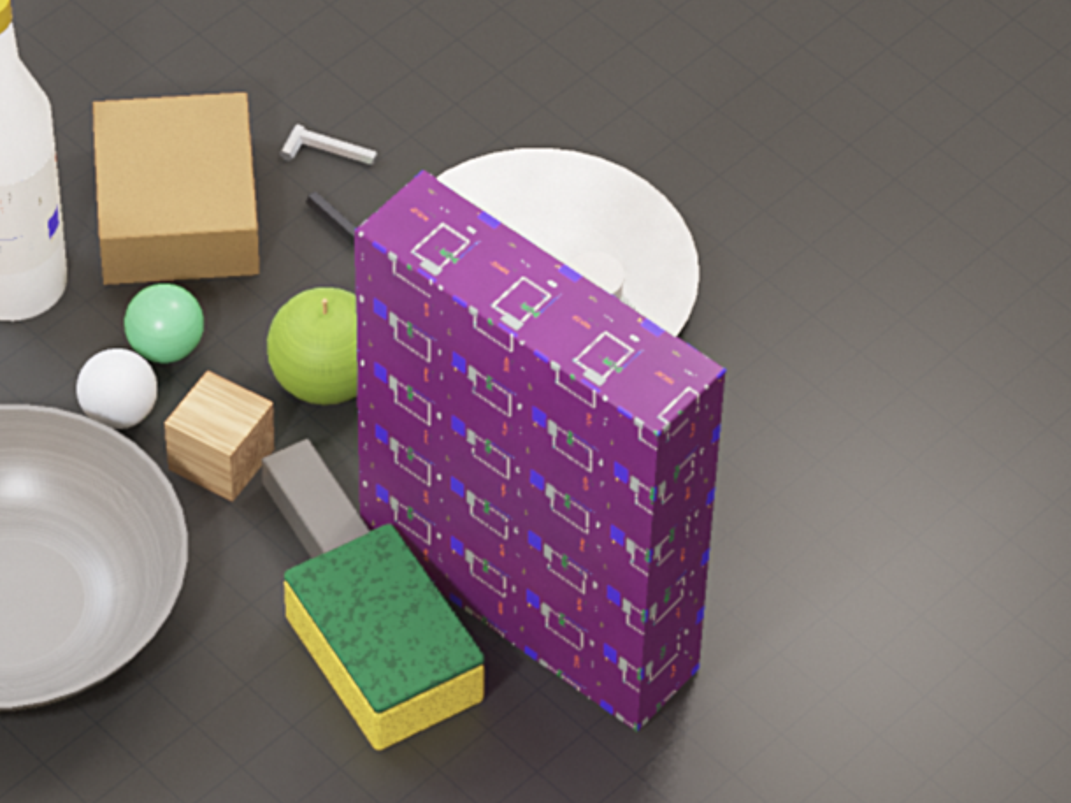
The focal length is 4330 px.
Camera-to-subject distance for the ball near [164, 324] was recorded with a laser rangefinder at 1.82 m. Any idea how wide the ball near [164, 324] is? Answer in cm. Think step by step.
Depth = 182.0 cm (from the question)
Edge pixels: (136, 350), (191, 296)
Span in pixels = sqrt((191 - 136)^2 + (350 - 296)^2) = 77 px
Actual span = depth * span in pixels / focal length = 182.0 * 77 / 4330 = 3.2 cm
